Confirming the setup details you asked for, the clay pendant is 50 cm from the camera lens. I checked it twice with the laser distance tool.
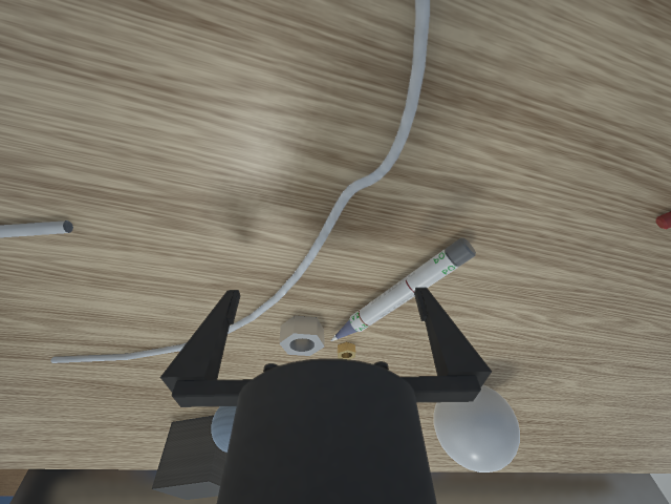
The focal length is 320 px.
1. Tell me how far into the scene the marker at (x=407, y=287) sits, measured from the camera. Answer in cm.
~17.7 cm
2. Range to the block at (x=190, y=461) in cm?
~28.2 cm
